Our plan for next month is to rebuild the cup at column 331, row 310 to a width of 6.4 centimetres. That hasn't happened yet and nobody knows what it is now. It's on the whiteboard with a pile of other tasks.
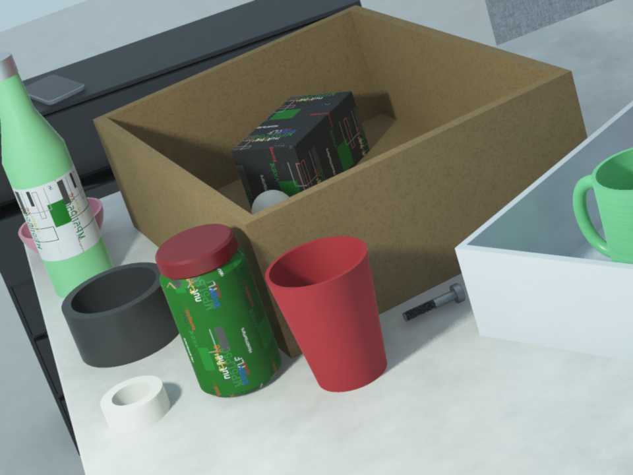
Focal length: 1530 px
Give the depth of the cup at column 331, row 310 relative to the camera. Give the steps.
Actual span ≈ 6.6 cm
Opposite edges: (293, 334), (374, 294)
Span in pixels = √((374 − 293)² + (334 − 294)²) = 90 px
Distance = focal length × actual span ÷ span in pixels = 1530 × 6.6 ÷ 90 = 112.2 cm
